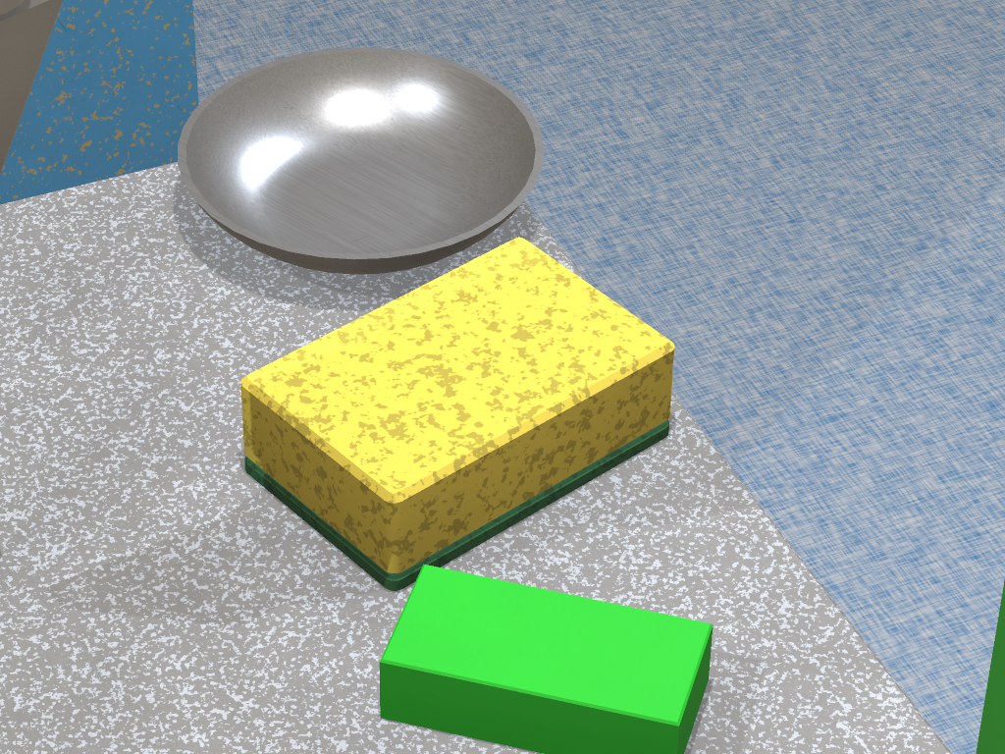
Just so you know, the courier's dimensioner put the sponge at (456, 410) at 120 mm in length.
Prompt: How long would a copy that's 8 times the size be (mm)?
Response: Going by the figure you gave, it's 960 mm.

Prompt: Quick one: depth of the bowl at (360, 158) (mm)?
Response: Along the camera's viewing axis, the bowl at (360, 158) is 1051 mm out.

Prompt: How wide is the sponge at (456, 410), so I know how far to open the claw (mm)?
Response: The width of the sponge at (456, 410) is 80 mm.

